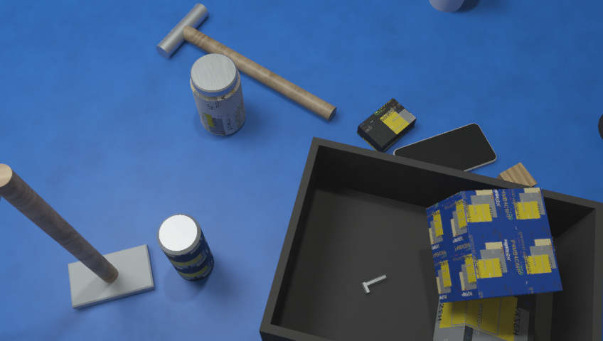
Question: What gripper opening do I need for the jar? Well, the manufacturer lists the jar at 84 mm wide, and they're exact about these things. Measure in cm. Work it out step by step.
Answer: Actual size = 8.4 cm (from the question)
So the width is 8.4 cm.
